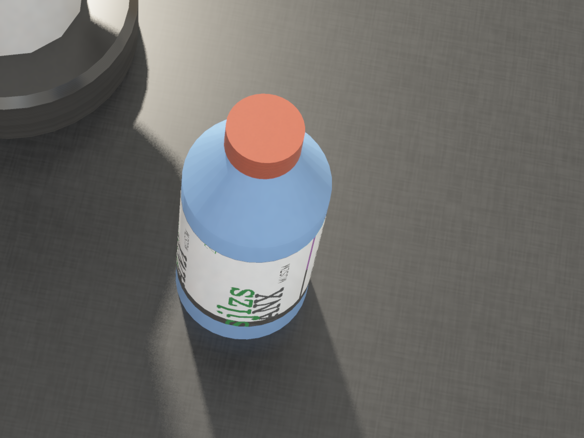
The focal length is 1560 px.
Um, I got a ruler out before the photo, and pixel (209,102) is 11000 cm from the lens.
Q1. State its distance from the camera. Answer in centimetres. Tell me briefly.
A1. Roughly 74.8 cm. The 11000 cm figure must have the wrong number or unit.

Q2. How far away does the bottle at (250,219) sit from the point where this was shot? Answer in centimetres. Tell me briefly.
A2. Roughly 60.3 cm from the viewpoint.

